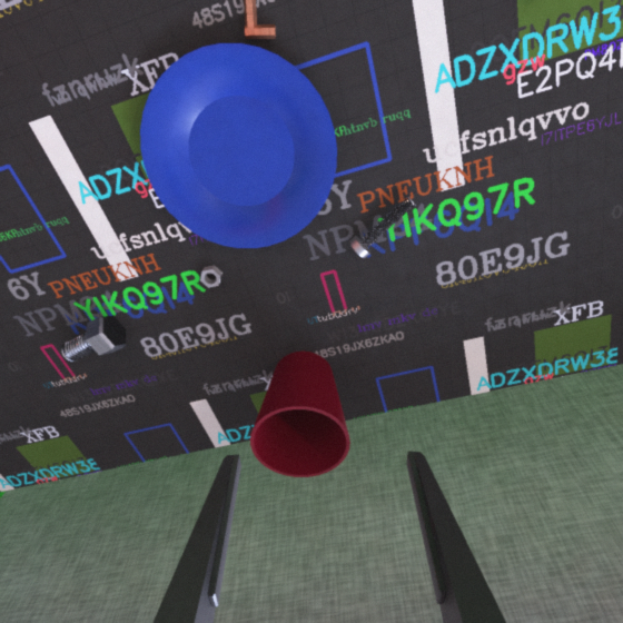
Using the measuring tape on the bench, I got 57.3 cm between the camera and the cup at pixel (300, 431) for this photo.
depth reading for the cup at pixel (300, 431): 57.3 cm
